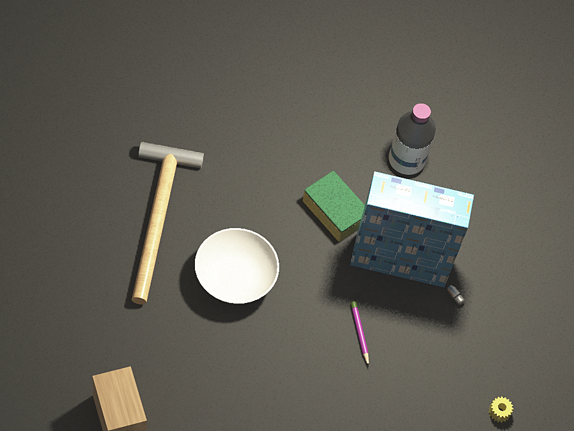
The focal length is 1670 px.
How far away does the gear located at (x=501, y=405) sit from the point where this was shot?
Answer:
2.71 m
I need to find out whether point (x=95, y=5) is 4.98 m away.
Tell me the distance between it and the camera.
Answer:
3.03 m
